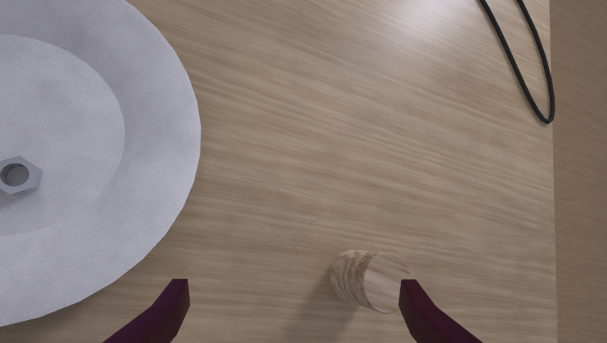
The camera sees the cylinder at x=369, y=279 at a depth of 192 millimetres.
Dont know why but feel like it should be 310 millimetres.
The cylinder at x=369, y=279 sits 192 millimetres from the camera.
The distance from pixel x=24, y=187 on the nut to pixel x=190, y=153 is 75 millimetres.
